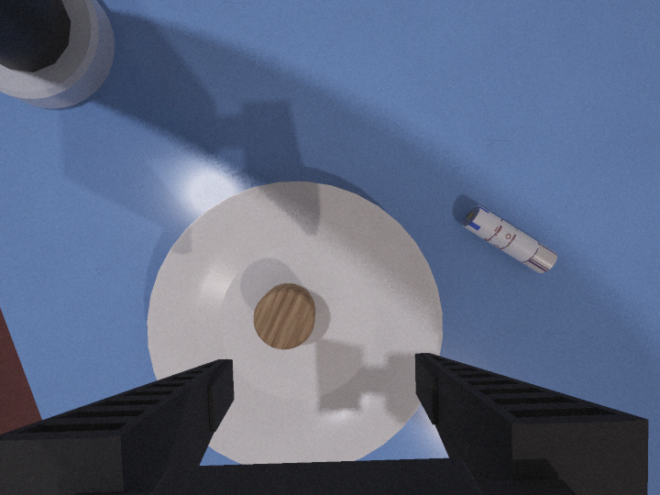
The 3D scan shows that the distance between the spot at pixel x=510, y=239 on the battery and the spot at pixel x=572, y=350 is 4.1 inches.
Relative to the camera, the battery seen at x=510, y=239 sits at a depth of 9.1 inches.
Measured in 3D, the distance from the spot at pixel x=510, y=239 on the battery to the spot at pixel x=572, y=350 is 4.1 inches.
